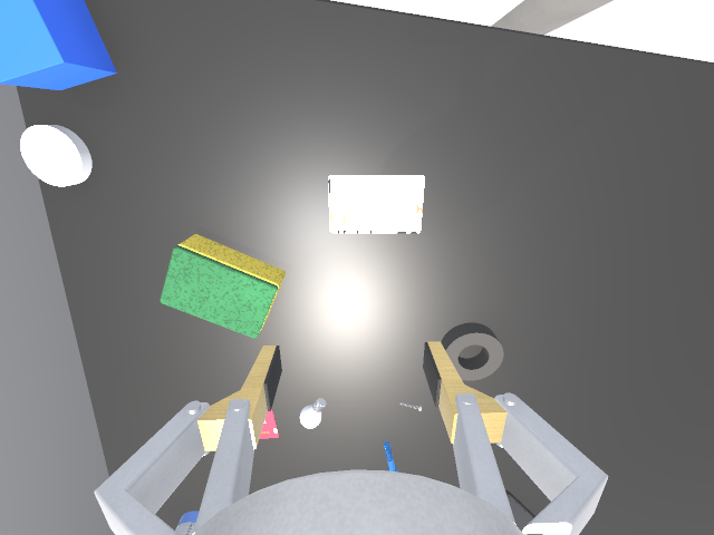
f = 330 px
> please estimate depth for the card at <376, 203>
304 mm
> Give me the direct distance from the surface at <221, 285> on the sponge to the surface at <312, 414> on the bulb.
188 mm
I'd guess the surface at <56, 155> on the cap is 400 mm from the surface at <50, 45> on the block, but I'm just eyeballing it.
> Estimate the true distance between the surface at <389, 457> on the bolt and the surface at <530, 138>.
392 mm
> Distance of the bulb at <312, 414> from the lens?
382 mm
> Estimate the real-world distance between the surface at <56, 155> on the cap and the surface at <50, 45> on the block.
100 mm
